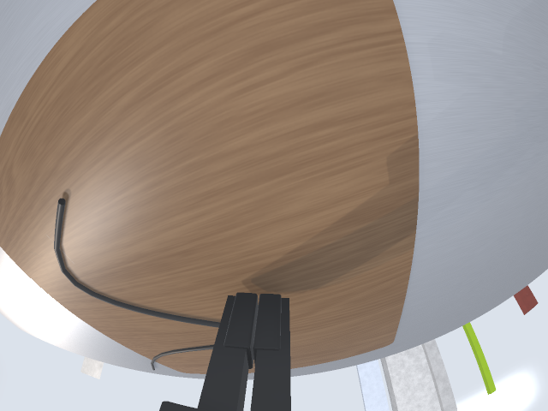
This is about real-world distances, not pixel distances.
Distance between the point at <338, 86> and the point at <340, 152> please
about 2 cm
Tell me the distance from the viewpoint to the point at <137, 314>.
about 14 cm
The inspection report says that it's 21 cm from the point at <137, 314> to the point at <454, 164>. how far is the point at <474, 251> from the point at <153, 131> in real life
about 19 cm
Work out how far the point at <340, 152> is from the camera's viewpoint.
about 7 cm
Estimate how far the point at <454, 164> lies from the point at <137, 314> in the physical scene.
21 cm
